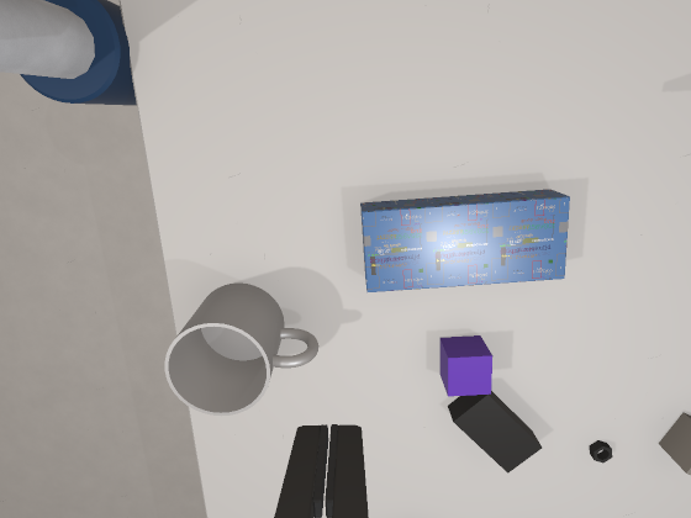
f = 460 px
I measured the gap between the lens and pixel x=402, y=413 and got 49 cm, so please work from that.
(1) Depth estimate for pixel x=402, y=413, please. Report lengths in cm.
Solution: 49 cm from the camera.
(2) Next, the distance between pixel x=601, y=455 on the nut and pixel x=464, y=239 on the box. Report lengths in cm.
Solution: 30.8 cm
